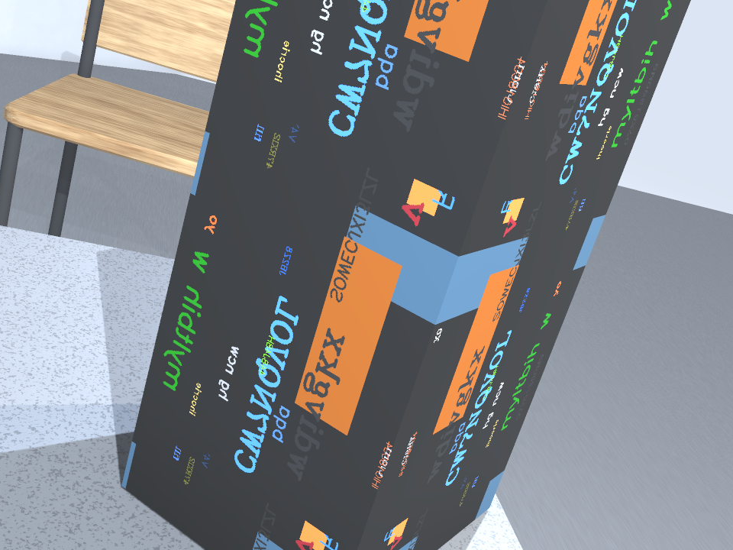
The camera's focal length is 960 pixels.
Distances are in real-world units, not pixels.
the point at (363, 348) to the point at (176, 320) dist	58 millimeters
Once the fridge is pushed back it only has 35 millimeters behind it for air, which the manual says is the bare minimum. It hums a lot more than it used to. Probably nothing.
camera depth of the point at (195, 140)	1906 millimeters
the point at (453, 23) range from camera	193 millimeters
